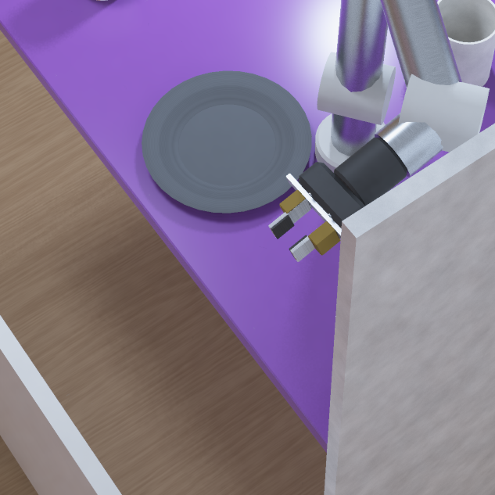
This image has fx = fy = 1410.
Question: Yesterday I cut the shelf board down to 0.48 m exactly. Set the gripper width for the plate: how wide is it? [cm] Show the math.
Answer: Distance from the camera ≈ 186.3 cm
Edges: (142, 137), (310, 145)
Span in pixels = √((310 - 142)² + (145 - 137)²) = 168 px
Physical span = distance from the camera × span in pixels / focal length = 186.3 × 168 / 1410 = 22.2 cm
